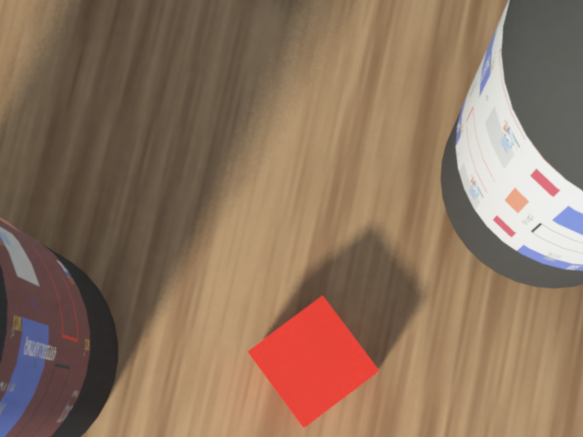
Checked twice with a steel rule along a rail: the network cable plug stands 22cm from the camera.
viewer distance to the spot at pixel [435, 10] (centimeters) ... 33.8
